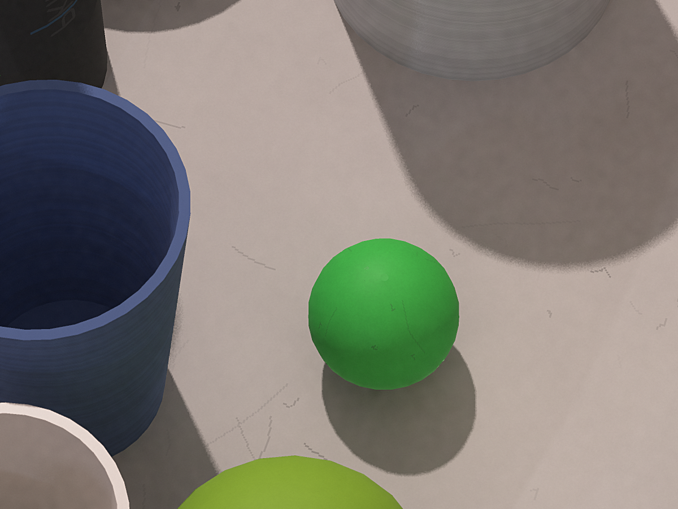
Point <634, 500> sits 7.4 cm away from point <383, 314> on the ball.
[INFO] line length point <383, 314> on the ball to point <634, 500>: 7.4 cm.
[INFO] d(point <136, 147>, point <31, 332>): 5.6 cm.
